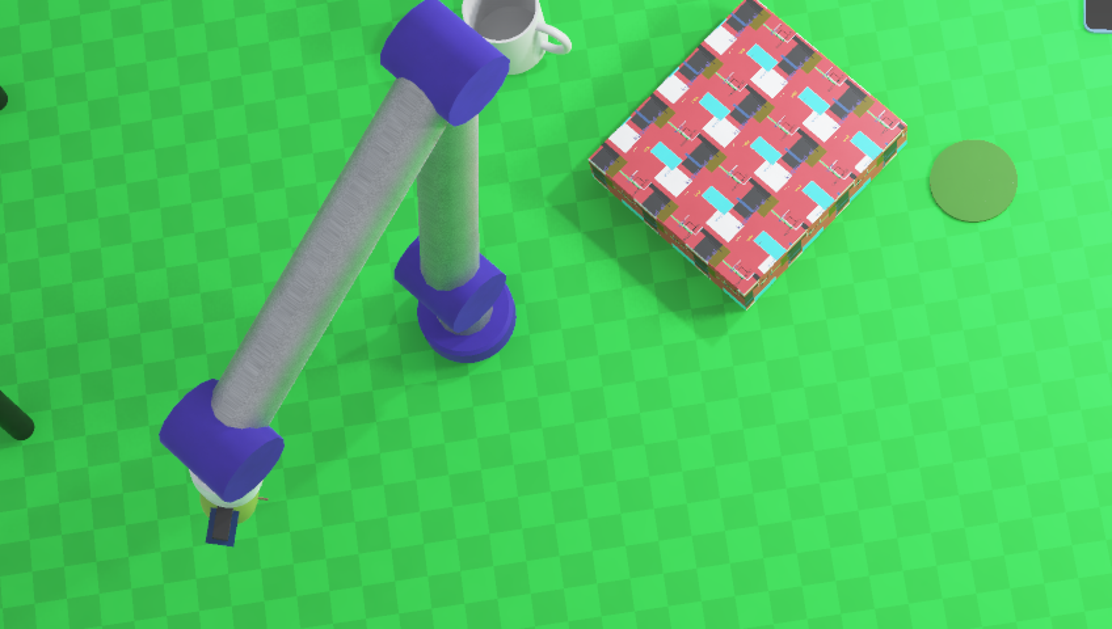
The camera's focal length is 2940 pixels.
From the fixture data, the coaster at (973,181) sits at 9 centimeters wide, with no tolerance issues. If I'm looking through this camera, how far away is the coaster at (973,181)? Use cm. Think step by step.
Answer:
True size = 9.0 cm (your figure)
Edge pixels: (930, 180), (1016, 180)
Apparent size = 1016 - 930 = 86 px
Distance from the camera = focal length * true size / apparent size = 2940 * 9.0 / 86 = 307.7 cm
